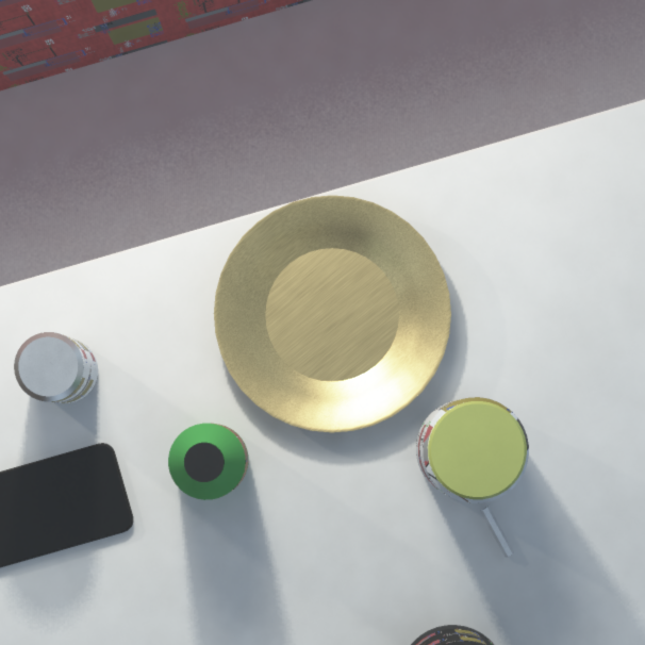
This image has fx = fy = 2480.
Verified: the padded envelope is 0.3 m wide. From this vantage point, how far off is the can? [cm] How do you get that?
True size ~ 5.2 cm
Edges: (55, 332), (55, 401)
Apparent size = 401 - 332 = 69 px
Depth = focal length * true size / apparent size = 2480 * 5.2 / 69 = 186.9 cm
